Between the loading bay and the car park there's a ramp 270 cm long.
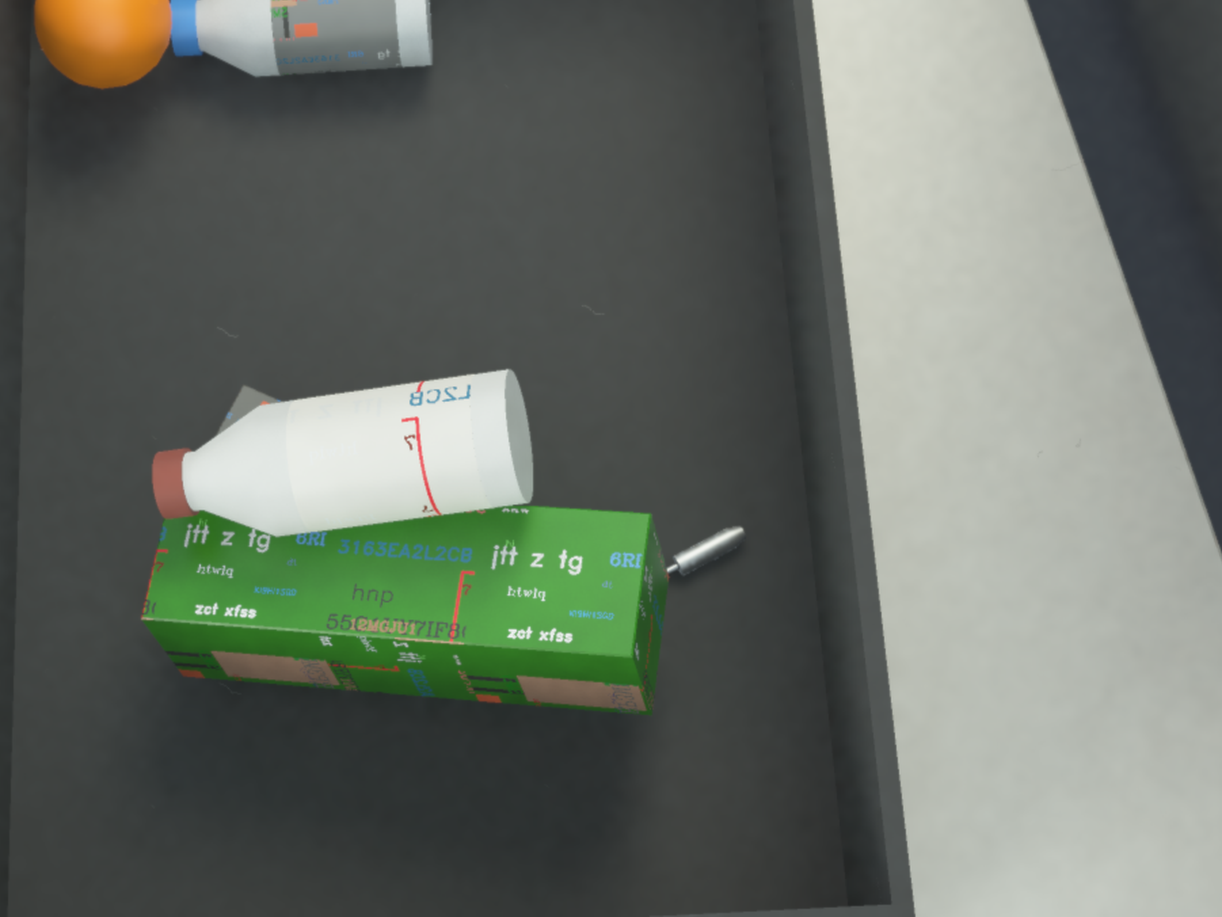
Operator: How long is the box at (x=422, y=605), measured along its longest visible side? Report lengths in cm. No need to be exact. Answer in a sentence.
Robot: I'd put the box at (x=422, y=605) at 23 cm.
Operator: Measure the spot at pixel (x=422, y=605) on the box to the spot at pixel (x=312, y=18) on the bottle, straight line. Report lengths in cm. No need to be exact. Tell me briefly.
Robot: Roughly 34 cm.
